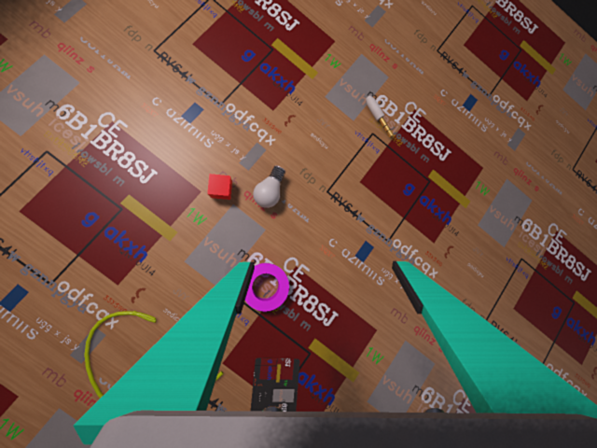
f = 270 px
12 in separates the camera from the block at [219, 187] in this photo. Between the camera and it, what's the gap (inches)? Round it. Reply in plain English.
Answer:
It's 12 in away.
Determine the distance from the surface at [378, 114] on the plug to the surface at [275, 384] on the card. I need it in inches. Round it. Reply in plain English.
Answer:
I get 14 in.
